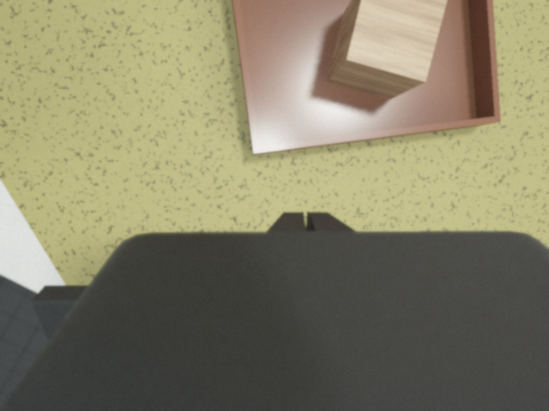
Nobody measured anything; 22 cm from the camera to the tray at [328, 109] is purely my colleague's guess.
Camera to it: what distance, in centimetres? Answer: About 19 centimetres from the camera.
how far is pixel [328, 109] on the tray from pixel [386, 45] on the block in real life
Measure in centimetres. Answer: They're about 4.6 centimetres apart.
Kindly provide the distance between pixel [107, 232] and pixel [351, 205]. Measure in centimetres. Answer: The distance is about 13.6 centimetres.
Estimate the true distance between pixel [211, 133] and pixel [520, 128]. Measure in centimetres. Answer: Around 17.9 centimetres.
